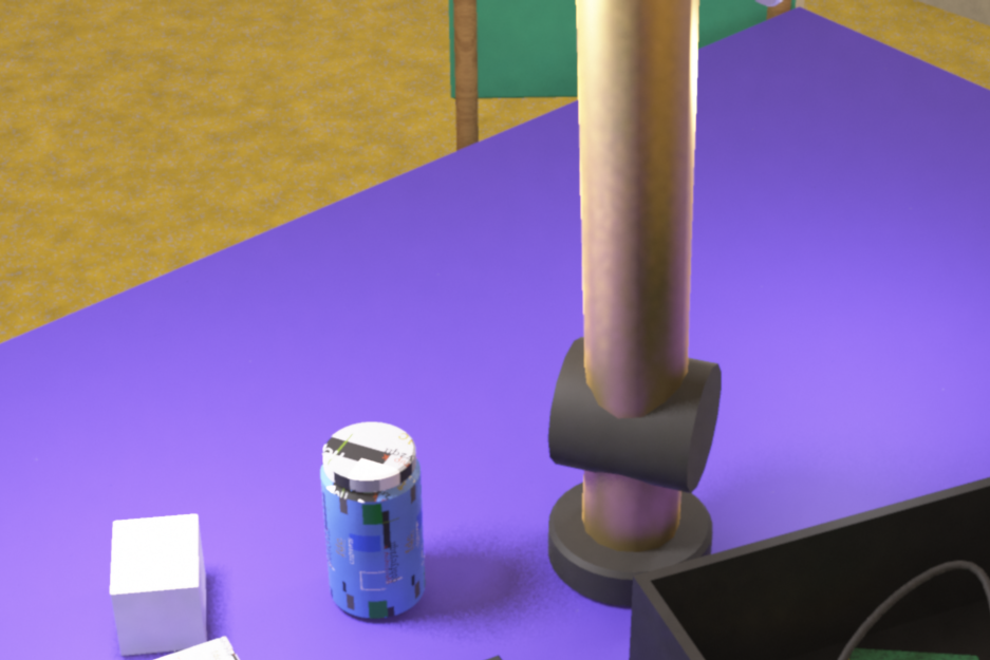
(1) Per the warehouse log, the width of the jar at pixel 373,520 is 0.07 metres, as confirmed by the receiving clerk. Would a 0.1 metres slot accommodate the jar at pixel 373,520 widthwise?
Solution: yes
